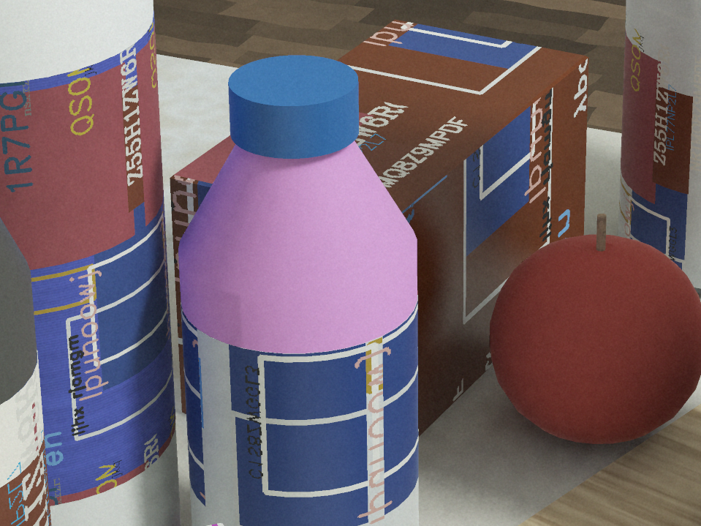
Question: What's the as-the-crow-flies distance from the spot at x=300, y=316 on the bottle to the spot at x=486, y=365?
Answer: approx. 17.1 cm

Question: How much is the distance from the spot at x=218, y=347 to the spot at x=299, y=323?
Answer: approx. 2.3 cm

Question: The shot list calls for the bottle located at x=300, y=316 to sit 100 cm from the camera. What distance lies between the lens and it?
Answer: approx. 59.5 cm

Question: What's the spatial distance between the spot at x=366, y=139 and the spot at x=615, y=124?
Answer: approx. 243.4 cm

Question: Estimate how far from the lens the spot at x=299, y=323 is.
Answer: approx. 59.6 cm

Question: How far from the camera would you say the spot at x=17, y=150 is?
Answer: approx. 58 cm

